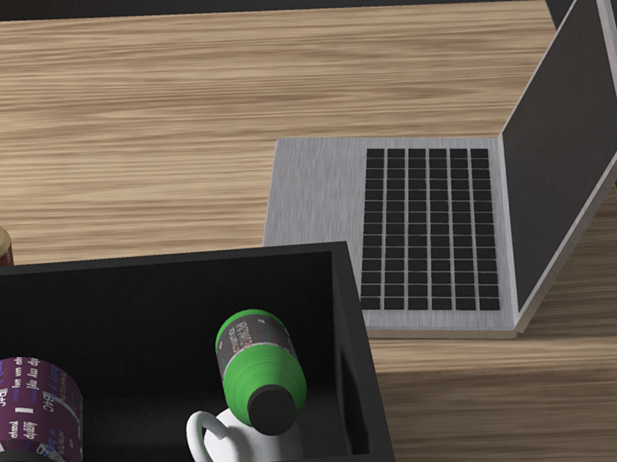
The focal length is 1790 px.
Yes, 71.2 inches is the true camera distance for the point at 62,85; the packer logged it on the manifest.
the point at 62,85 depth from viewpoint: 71.2 inches
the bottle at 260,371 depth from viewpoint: 45 inches
